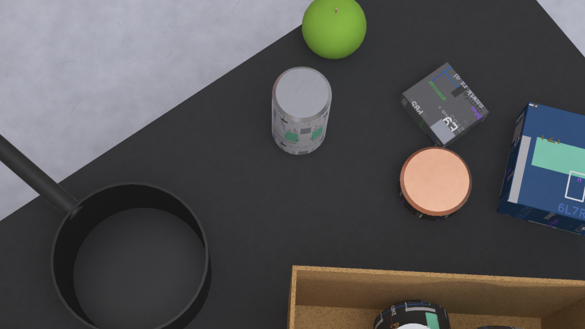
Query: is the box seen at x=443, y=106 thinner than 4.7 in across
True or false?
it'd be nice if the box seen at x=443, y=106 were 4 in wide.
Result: true
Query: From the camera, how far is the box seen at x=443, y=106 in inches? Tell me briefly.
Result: Somewhere near 43.4 in.
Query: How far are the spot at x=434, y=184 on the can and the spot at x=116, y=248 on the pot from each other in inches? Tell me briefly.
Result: Looks like 15 in.
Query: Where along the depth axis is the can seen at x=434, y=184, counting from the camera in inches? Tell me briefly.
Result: Roughly 42.2 in.
